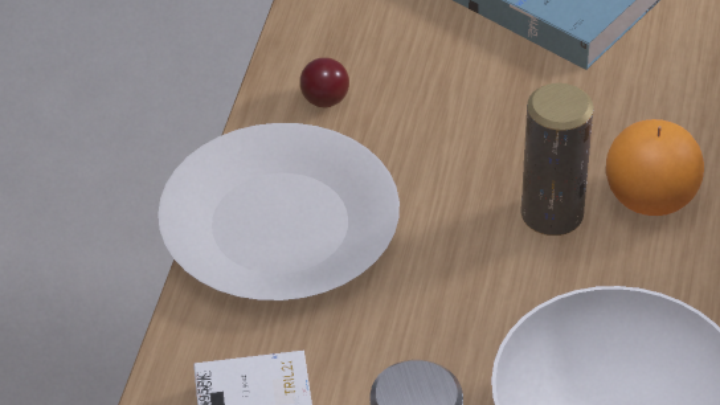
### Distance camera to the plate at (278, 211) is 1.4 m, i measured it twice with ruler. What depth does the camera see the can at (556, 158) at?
It's 1.33 m away.

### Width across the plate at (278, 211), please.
0.16 m wide.

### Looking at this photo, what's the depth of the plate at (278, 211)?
The depth is 1.4 m.

